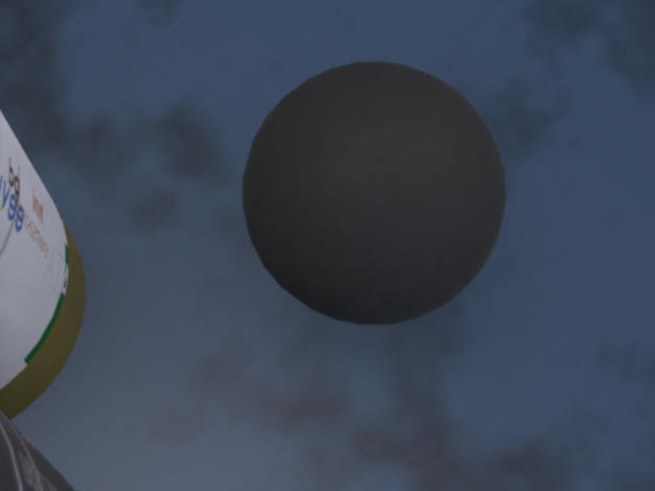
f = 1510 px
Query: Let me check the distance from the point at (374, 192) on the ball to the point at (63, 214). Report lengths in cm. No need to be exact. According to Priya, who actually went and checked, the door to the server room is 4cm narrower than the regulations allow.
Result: 8cm
